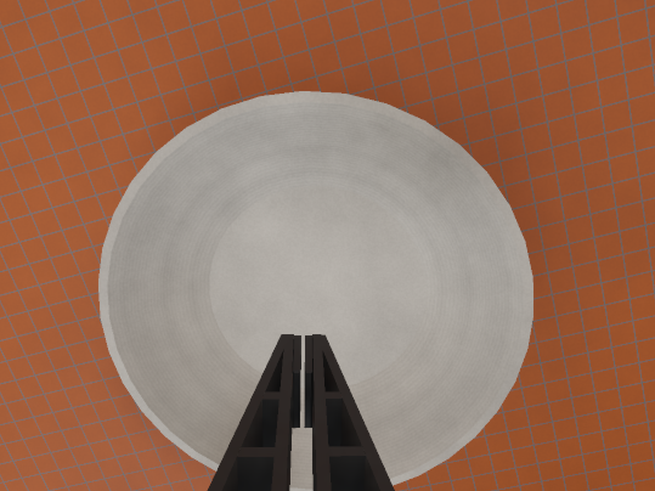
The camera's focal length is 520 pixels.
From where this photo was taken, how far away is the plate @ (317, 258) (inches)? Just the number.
7.3
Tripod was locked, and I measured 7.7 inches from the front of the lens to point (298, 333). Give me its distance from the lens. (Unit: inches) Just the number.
7.7
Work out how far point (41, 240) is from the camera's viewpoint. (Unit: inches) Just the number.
7.7
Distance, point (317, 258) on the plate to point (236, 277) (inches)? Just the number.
1.2
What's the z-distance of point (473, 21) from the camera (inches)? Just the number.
6.5
